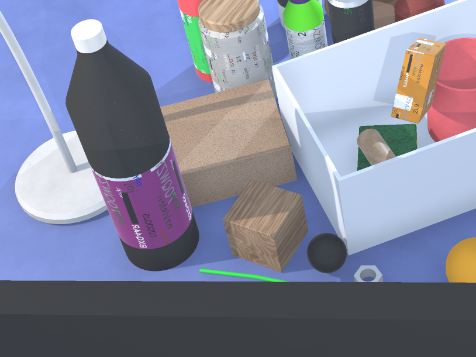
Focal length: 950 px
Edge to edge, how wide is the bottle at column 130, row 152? 85 millimeters.
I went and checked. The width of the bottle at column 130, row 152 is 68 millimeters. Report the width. 68 millimeters.
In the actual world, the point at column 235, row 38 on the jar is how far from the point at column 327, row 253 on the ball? 229 millimeters.
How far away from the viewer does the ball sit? 789 millimeters.
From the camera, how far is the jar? 891 millimeters.
